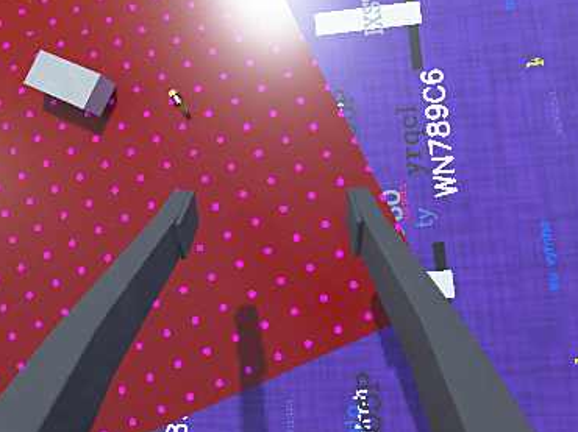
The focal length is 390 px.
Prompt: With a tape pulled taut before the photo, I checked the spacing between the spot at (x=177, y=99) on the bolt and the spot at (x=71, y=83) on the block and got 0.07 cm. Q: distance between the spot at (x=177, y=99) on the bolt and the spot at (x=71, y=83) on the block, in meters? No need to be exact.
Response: About 0.07 m, going by the photo. Is 0.07 cm a typo?

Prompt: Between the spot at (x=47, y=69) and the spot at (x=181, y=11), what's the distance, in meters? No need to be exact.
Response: ~0.1 m

